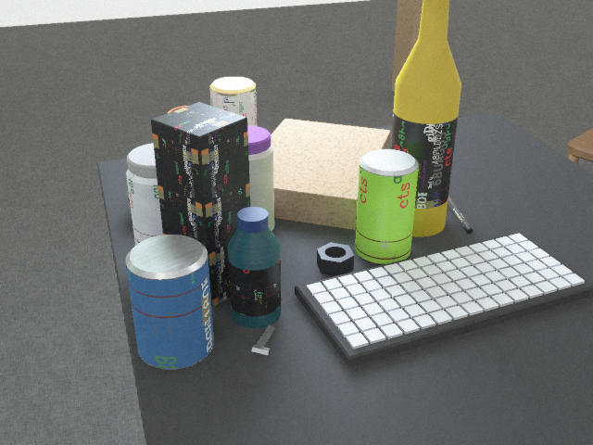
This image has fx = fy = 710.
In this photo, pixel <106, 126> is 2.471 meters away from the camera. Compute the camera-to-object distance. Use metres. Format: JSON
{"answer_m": 2.471}

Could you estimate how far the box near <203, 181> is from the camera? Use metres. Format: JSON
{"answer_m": 0.514}

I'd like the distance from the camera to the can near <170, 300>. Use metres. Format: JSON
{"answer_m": 0.474}

